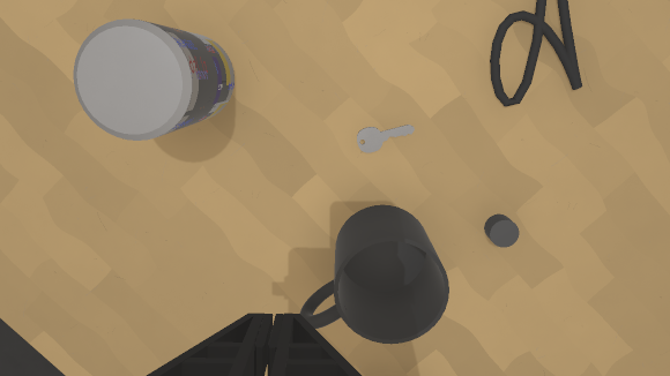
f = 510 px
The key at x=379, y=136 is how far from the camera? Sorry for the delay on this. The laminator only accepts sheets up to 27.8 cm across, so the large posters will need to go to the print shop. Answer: Looks like 39.9 cm.
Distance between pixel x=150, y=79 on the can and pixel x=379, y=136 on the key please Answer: Straight line: 18.4 cm.
